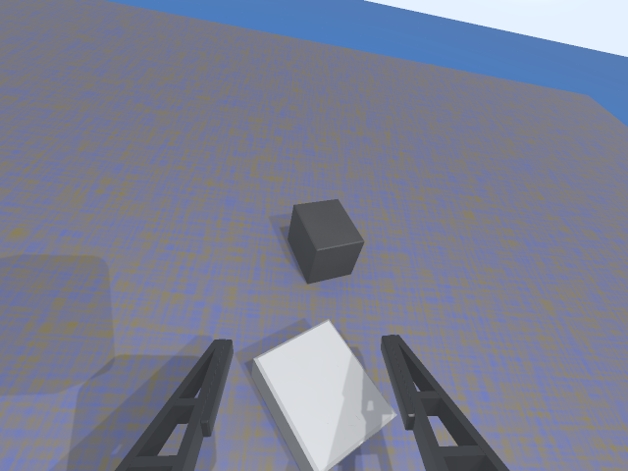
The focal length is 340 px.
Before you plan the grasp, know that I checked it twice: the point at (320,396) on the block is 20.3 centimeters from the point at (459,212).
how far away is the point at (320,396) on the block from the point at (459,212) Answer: 20.3 centimeters
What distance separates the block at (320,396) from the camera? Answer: ~14.2 centimeters
